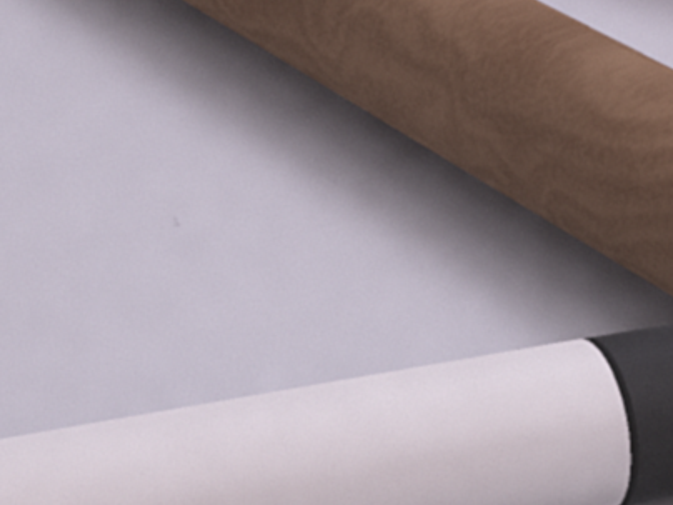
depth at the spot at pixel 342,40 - 31 centimeters.
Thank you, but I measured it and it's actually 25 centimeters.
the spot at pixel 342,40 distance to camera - 25 centimeters.
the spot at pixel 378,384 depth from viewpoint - 19 centimeters.
